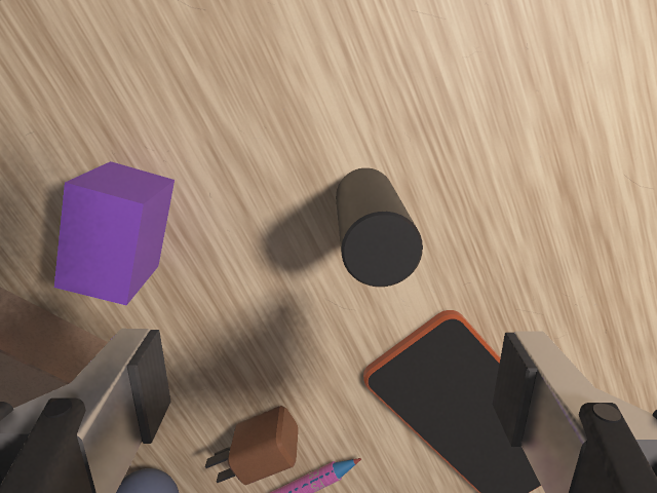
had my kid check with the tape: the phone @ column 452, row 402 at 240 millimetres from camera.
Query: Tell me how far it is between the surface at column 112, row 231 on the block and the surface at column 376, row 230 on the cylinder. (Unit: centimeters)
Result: 9.9
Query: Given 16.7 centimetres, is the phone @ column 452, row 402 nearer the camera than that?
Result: No.
